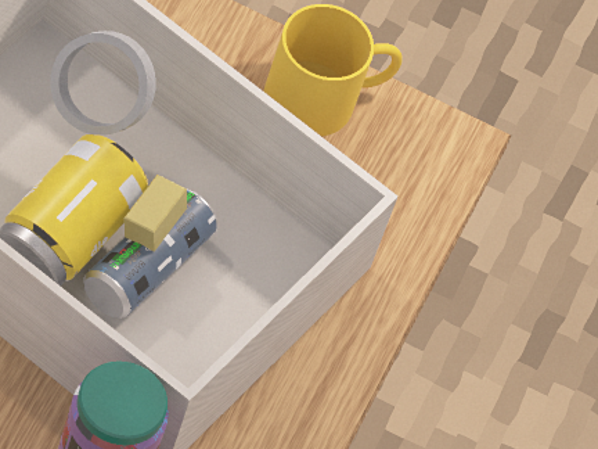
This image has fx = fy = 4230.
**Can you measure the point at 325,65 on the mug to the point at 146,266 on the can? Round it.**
approx. 0.3 m

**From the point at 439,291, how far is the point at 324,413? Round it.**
approx. 1.2 m

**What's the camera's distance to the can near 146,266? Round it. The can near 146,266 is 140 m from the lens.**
It looks closer to 3.8 m, so I'd double-check that 140 m.

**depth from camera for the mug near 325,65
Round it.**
approx. 4 m

